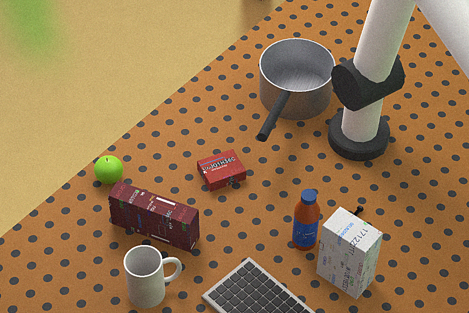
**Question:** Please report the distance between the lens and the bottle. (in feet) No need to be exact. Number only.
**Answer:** 6

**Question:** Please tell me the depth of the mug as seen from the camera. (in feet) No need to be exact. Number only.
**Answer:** 6

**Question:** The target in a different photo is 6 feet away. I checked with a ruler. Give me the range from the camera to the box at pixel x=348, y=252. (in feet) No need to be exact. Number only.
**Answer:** 6

